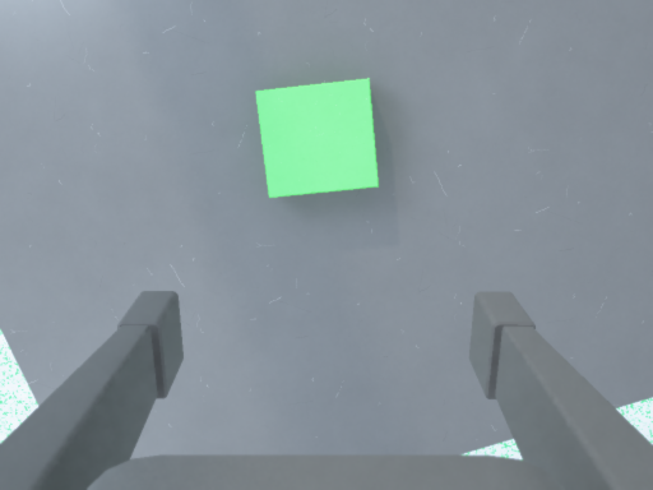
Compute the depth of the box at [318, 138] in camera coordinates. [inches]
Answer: 15 in
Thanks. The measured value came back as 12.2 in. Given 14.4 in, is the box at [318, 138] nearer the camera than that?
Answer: yes
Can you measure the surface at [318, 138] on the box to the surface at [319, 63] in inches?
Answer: 1.7 in
